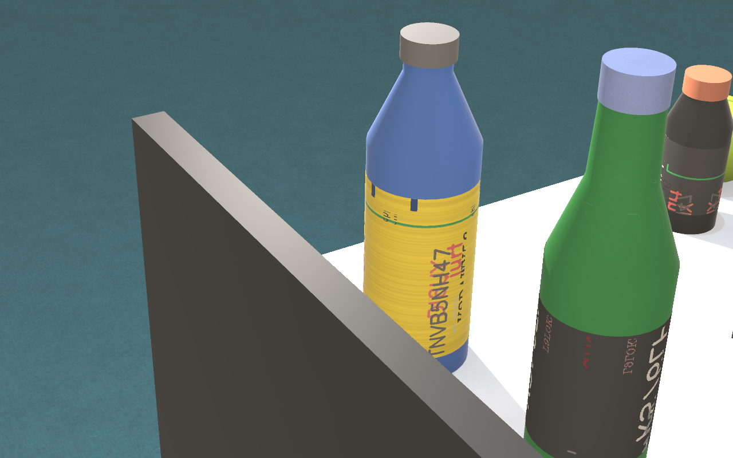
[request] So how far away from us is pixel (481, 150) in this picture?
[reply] 25.1 inches
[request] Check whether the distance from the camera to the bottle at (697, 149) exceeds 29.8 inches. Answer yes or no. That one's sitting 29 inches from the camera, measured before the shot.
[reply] no
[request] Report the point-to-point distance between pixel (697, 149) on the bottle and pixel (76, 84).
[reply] 95.1 inches
